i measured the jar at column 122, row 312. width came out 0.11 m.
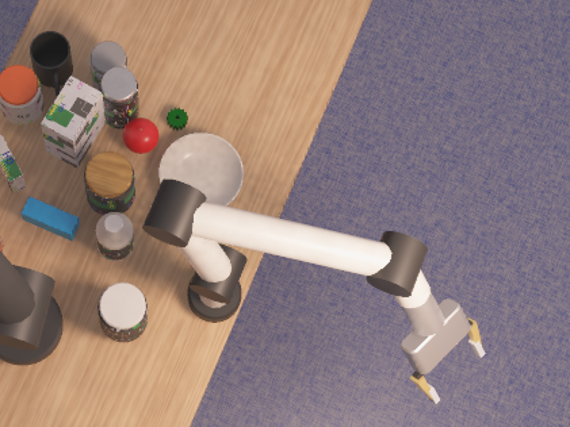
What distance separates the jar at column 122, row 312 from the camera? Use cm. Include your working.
Real span ≈ 11.0 cm (your figure)
Opposite edges: (98, 312), (146, 312)
Apparent span = 146 - 98 = 48 px
Focal length ≈ 1510 px
Distance = focal length · real span / apparent span = 1510 · 11.0 / 48 = 346.0 cm
